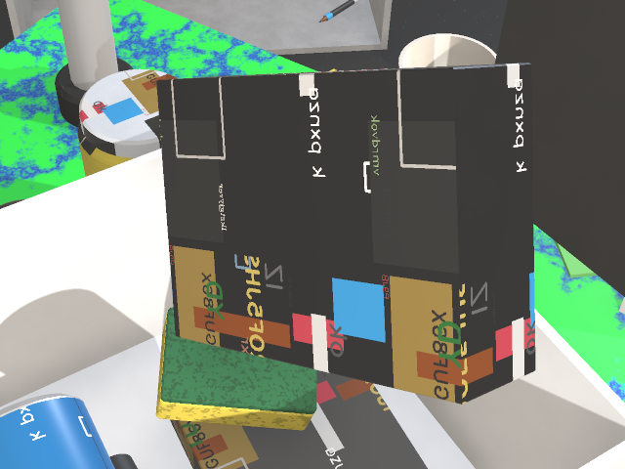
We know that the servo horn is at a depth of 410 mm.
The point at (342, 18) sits 2558 mm from the camera.
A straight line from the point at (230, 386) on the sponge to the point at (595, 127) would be 263 mm long.
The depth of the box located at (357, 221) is 485 mm.
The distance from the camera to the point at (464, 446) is 663 mm.
